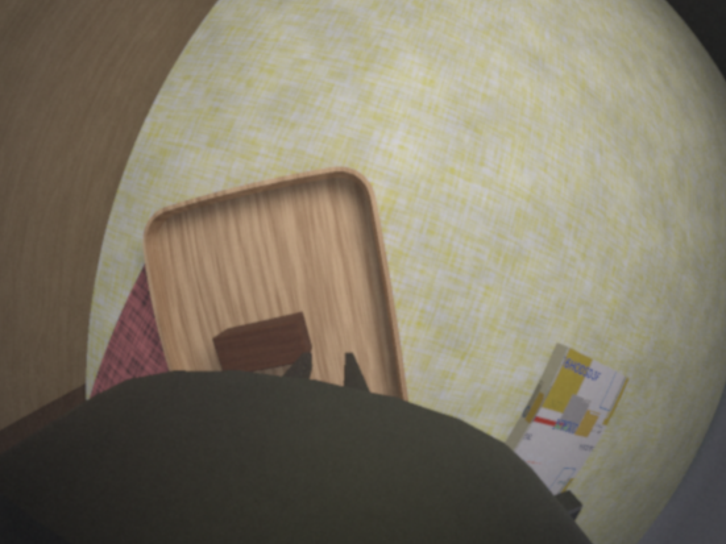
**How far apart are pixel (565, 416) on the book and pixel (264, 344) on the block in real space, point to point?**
28.1 centimetres.

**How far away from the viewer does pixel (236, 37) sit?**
20.1 centimetres.

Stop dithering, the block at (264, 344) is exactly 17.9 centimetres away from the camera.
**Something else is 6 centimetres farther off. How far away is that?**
23.9 centimetres.

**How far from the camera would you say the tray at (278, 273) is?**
21.1 centimetres.

